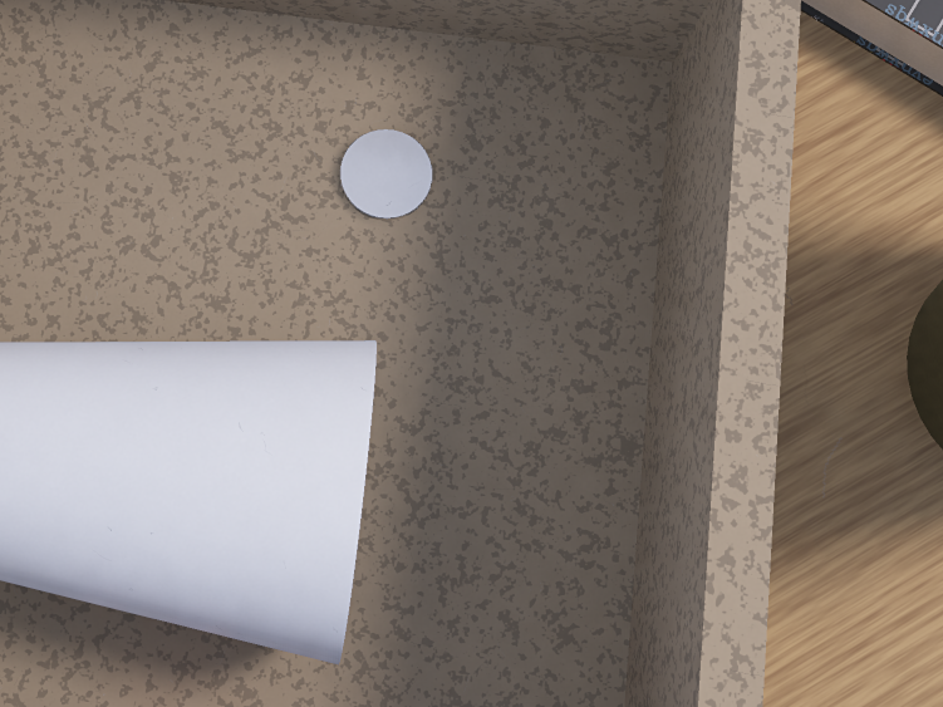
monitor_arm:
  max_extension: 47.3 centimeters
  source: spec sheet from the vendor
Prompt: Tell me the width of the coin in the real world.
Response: 2.2 centimeters

